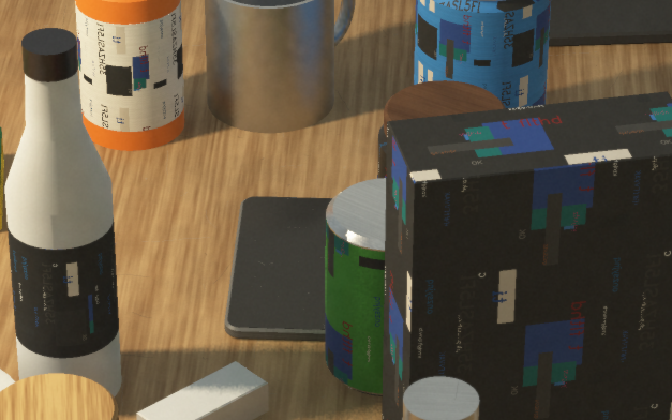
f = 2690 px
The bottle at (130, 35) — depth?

1.76 m

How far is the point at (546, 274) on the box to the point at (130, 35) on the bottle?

0.43 m

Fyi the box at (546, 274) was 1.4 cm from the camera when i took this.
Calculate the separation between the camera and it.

Roughly 1.44 m. The 1.4 cm figure must have the wrong number or unit.

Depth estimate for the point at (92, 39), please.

1.77 m

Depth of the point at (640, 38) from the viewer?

1.92 m

